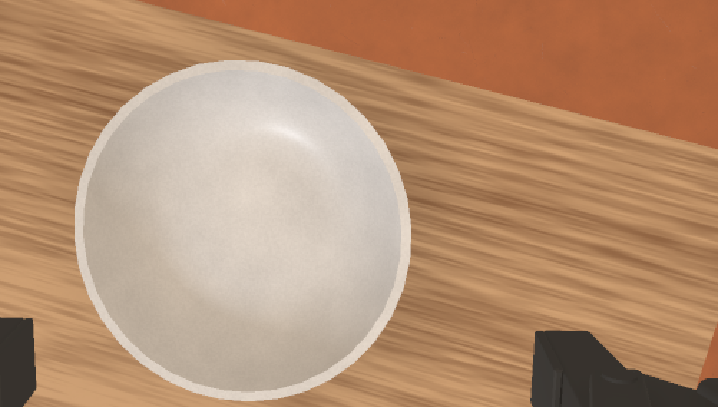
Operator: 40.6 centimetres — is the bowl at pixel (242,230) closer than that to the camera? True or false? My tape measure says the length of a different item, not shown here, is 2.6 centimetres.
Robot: True.
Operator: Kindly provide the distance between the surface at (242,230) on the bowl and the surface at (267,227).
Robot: Roughly 0.8 centimetres.
